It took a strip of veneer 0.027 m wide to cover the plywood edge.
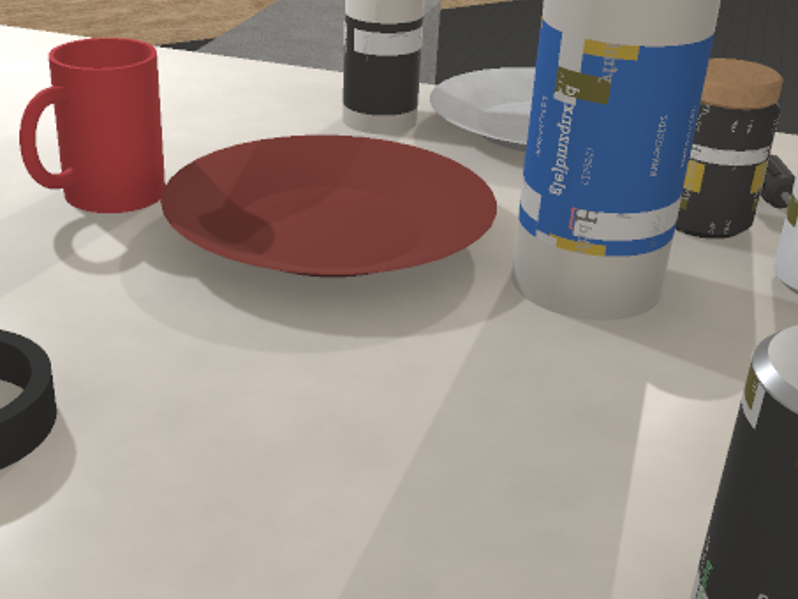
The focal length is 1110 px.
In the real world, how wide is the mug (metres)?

0.09 m

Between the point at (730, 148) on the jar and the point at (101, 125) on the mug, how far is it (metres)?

0.388 m

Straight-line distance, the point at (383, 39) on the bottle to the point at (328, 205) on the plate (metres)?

0.163 m

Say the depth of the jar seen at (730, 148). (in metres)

0.675 m

